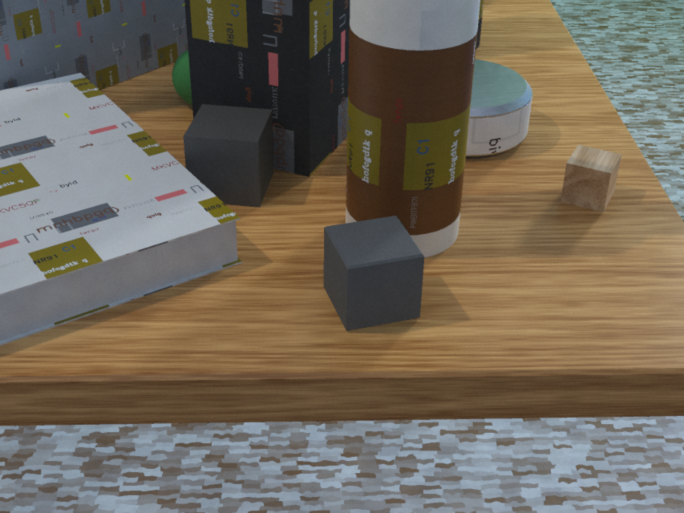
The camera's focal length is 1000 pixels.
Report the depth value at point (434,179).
50.6 centimeters.

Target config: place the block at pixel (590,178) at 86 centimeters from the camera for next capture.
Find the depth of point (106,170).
54.8 centimeters.

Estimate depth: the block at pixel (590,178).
56.6 centimeters.

